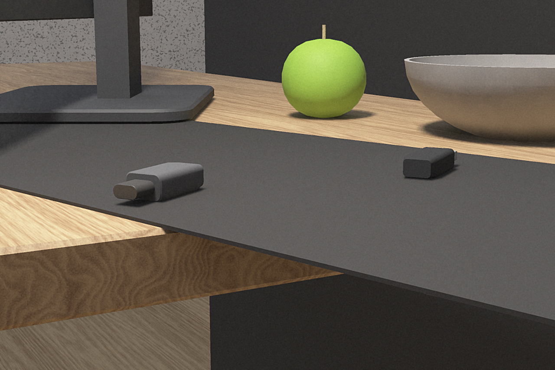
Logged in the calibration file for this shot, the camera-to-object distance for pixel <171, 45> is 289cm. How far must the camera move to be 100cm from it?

Going by the figure you gave, it's 189cm.

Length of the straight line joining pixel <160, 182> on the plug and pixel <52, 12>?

It comes to 27cm.

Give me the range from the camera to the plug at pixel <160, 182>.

Depth: 38.5cm.

